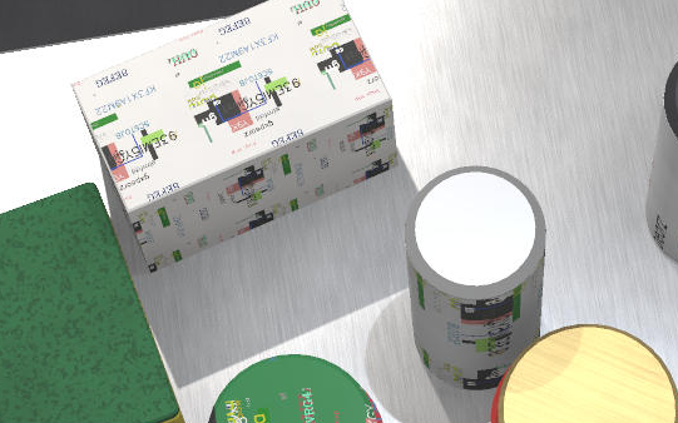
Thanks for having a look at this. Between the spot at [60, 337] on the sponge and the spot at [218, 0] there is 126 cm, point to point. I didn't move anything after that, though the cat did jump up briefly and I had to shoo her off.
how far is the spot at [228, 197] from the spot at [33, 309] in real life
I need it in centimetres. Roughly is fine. 11
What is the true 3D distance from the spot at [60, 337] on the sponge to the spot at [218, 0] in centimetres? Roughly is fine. 126
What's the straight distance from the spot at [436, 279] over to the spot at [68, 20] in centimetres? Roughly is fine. 140
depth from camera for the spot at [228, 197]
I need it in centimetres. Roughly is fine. 130
